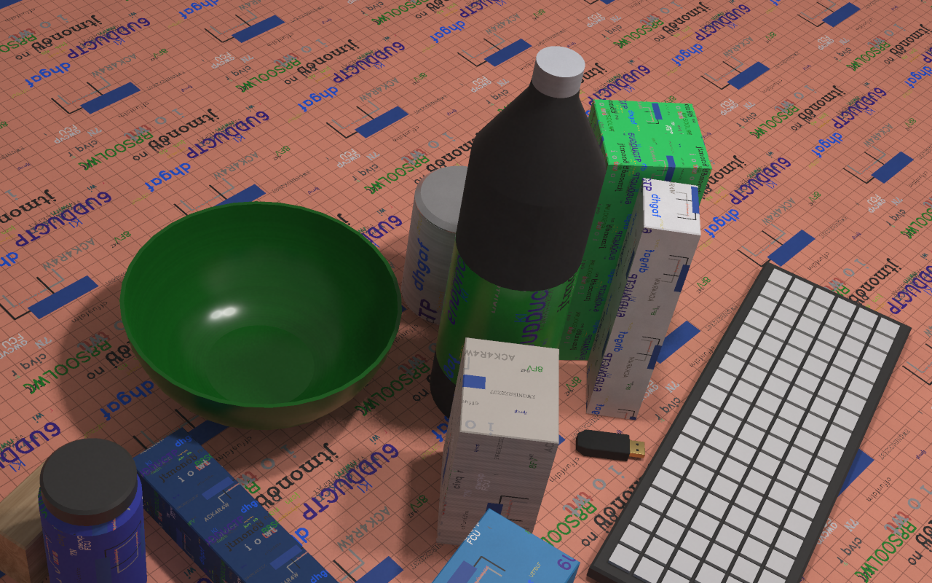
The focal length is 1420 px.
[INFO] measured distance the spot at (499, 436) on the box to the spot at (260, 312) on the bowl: 28 centimetres.
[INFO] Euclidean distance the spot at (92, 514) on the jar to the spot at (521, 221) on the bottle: 31 centimetres.
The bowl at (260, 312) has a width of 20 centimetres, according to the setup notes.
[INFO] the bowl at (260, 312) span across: 20 centimetres.
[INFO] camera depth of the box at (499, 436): 91 centimetres.
